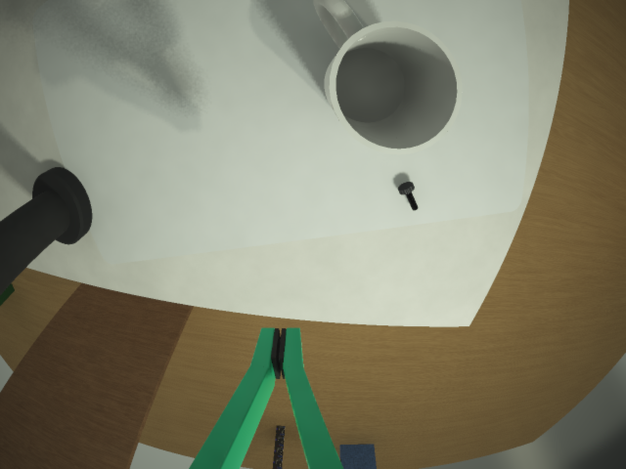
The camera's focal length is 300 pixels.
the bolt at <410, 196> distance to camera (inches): 9.7
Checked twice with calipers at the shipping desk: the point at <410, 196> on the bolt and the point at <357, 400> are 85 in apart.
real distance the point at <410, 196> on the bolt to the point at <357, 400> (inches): 85
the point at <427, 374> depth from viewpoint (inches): 71.5
